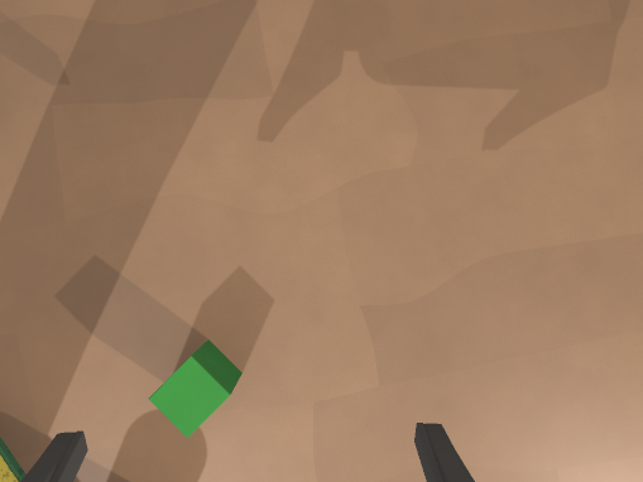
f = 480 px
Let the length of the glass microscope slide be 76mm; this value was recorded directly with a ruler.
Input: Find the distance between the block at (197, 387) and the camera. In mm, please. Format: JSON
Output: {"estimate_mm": 216}
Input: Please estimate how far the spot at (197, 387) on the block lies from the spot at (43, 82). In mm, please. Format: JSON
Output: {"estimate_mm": 182}
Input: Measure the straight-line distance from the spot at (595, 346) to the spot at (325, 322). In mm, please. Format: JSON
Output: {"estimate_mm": 142}
